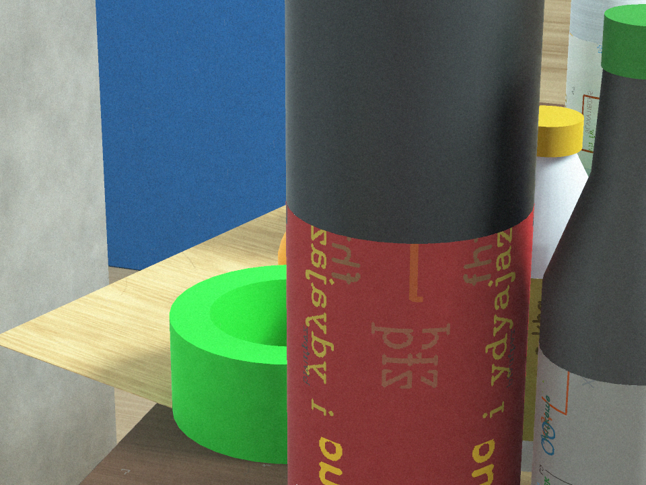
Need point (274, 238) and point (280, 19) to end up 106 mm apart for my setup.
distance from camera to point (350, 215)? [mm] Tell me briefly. Roughly 560 mm.
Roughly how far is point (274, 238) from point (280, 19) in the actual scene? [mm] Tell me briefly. Close to 1803 mm.
